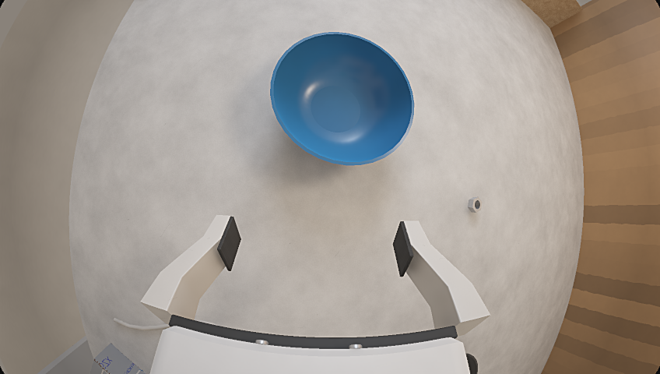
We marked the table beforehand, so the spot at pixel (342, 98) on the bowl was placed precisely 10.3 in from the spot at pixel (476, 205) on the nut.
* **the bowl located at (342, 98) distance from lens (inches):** 11
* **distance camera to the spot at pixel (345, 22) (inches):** 11.5
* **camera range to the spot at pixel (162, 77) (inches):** 9.2
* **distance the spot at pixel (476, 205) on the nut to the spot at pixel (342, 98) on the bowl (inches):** 10.3
